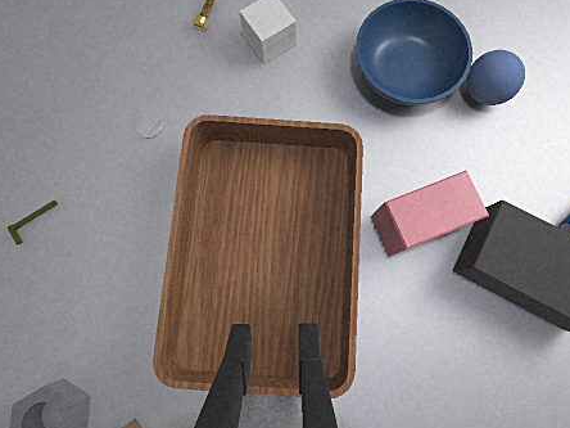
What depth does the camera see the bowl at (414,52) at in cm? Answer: 31.8 centimetres.
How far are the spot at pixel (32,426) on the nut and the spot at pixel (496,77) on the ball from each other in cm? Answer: 39 centimetres.
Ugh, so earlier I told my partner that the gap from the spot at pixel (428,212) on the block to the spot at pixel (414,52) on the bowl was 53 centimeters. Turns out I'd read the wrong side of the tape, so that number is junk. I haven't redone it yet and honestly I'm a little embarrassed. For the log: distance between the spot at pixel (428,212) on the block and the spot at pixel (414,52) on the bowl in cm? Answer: 15 centimetres.
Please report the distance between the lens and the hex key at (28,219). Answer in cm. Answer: 29.8 centimetres.
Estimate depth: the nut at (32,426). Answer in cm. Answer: 26.5 centimetres.
